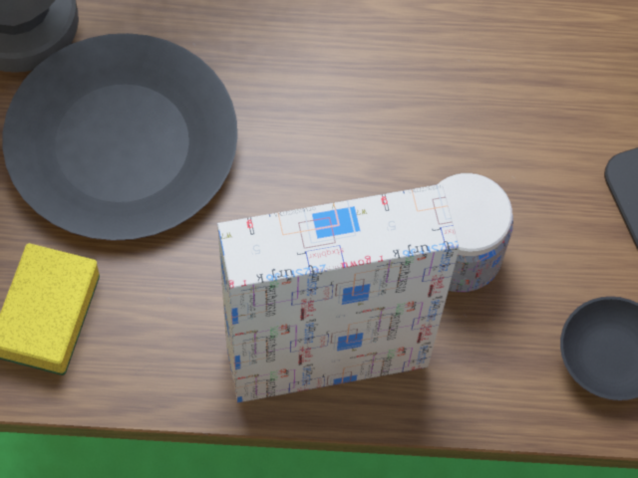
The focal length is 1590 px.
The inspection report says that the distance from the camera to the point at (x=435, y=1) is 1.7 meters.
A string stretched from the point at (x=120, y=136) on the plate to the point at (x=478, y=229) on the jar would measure 0.4 meters.
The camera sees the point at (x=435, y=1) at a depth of 1.7 meters.
